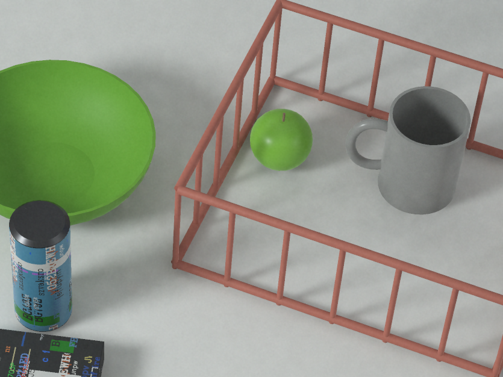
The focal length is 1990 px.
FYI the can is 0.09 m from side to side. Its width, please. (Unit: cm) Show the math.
True size = 9.0 cm, as given
No estimate is needed, so the answer is 9.0 cm.
